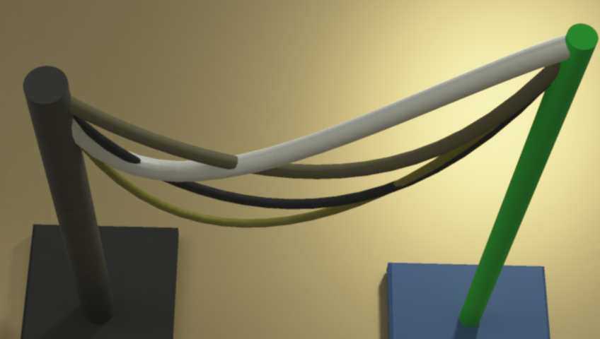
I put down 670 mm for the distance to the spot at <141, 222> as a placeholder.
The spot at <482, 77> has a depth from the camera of 602 mm.
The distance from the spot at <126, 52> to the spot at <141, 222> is 134 mm.
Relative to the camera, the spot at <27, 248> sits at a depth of 885 mm.
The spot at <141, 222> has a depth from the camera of 897 mm.
